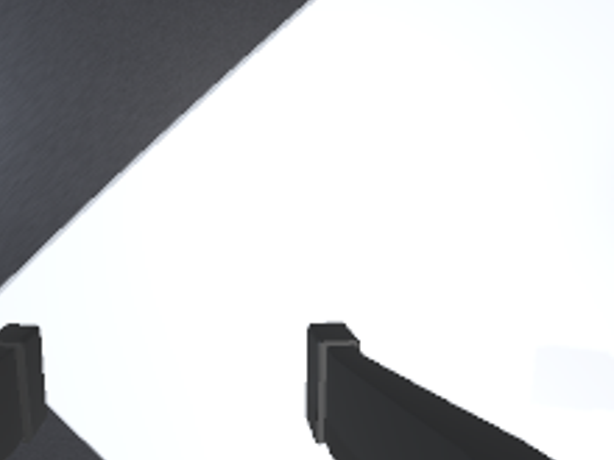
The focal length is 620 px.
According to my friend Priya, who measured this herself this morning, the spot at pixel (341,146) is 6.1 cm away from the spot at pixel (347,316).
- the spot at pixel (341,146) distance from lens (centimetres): 21.5
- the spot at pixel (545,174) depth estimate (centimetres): 22.9
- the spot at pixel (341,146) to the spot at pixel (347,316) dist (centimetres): 6.1
